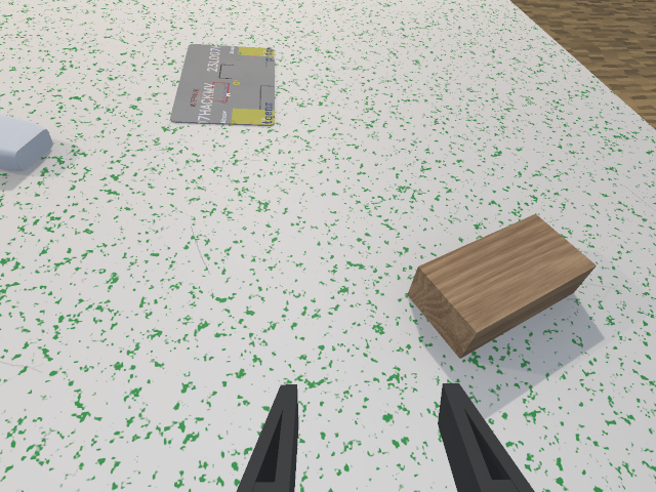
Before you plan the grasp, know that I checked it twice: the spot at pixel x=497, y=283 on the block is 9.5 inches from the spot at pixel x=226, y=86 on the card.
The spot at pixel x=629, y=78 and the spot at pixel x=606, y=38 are 17.9 inches apart.
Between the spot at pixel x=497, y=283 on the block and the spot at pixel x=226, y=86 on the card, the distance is 9.5 inches.
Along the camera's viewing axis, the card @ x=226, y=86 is 13.5 inches out.
